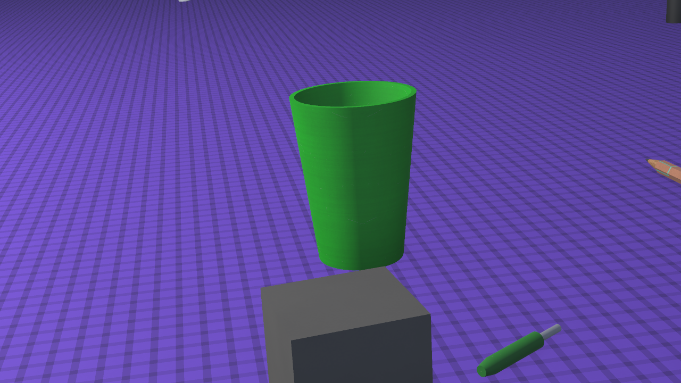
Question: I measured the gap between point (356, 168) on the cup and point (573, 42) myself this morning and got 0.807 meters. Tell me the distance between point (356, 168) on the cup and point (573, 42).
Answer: 0.807 meters

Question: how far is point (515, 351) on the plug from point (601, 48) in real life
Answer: roughly 0.841 meters

